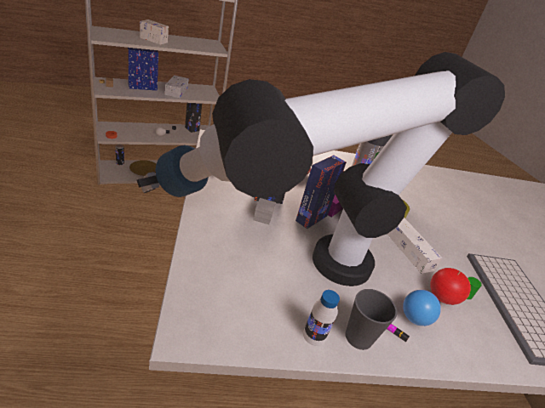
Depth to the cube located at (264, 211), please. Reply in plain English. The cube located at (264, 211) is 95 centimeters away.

95 centimeters, going by the figure you gave.

